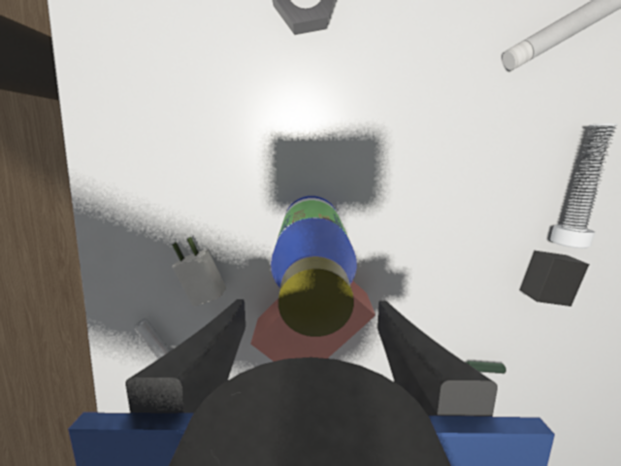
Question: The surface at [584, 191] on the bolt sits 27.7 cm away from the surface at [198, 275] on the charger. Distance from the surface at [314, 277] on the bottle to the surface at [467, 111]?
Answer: 17.8 cm.

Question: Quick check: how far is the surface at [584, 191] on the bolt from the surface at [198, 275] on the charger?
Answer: 27.7 cm.

